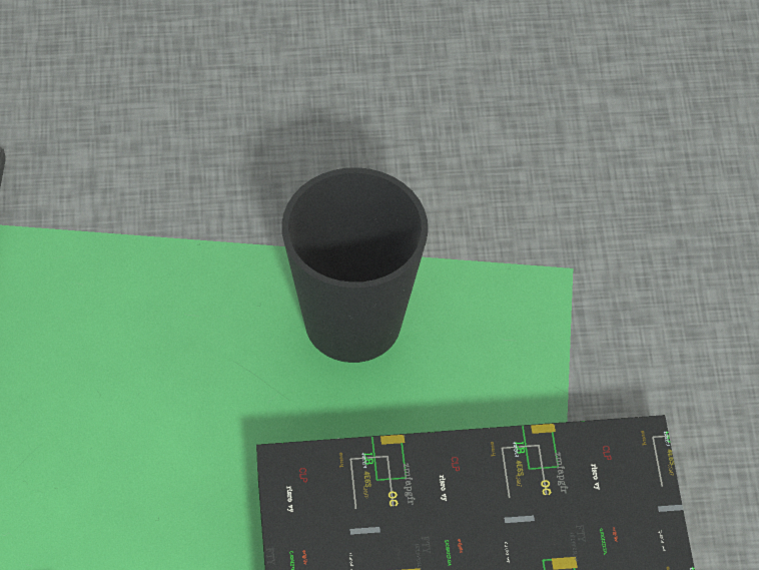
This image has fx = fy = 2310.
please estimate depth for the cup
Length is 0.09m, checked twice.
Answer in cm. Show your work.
Actual span = 9.0 cm (from the question)
Edge pixels: (340, 169), (385, 351)
Apparent span = √((385 − 340)² + (351 − 169)²) = 187 px
Distance from the camera = focal length × actual span / apparent span = 2310 × 9.0 / 187 = 111.2 cm
